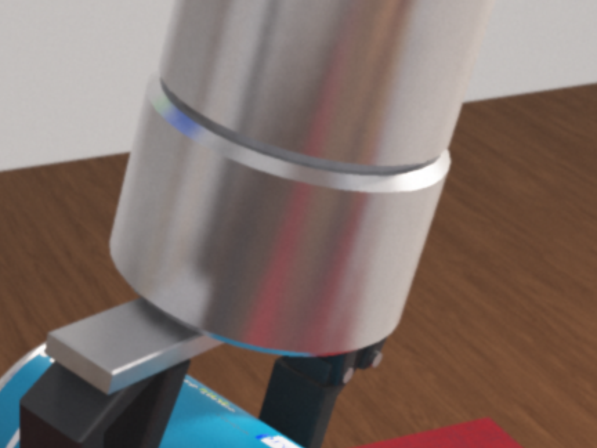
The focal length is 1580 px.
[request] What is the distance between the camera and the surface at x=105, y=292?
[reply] 3.425 m.
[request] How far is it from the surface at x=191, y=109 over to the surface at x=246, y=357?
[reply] 2.794 m.
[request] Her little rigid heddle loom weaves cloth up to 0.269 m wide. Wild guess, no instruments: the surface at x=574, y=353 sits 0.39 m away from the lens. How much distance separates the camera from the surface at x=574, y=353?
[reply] 3.113 m.
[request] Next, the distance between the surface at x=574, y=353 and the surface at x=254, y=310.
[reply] 2.828 m.
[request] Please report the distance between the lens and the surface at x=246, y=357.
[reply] 3.122 m.
